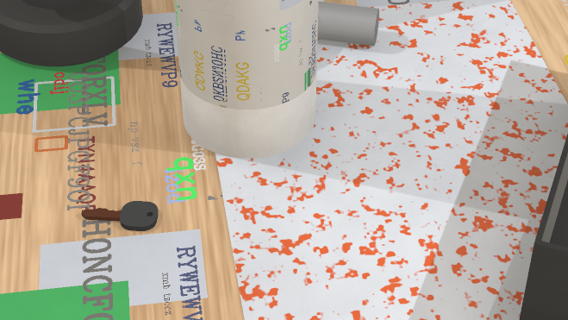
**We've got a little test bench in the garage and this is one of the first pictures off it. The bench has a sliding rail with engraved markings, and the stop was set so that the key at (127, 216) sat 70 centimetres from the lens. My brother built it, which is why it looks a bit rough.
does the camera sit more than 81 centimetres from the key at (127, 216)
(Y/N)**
N

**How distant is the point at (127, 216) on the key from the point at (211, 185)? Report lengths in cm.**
6 centimetres

